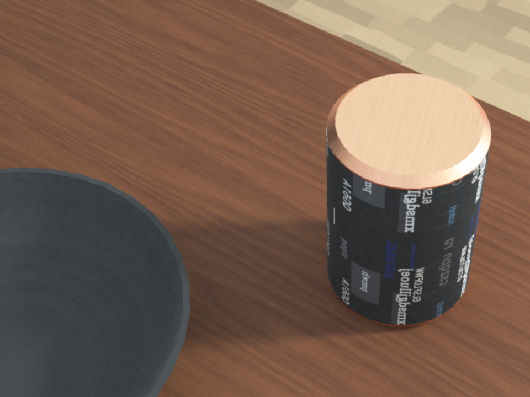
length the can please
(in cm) around 12.6 cm
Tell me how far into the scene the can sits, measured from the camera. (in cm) around 43.4 cm
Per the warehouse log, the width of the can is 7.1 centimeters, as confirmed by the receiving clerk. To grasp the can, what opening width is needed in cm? 7.1 cm
